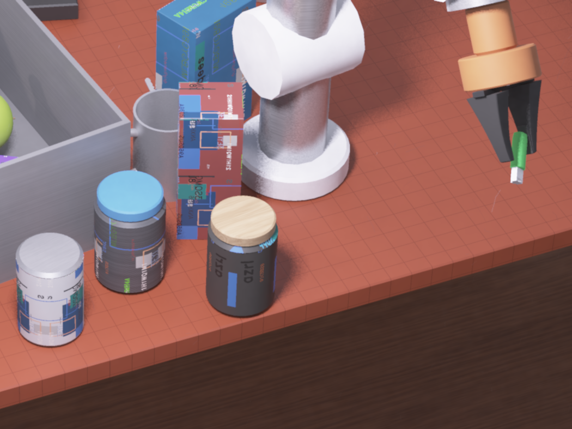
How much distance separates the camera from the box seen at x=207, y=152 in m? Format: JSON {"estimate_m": 3.05}
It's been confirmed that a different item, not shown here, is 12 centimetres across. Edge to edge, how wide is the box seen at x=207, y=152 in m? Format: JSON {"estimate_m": 0.07}
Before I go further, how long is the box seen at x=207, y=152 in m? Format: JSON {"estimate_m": 0.17}
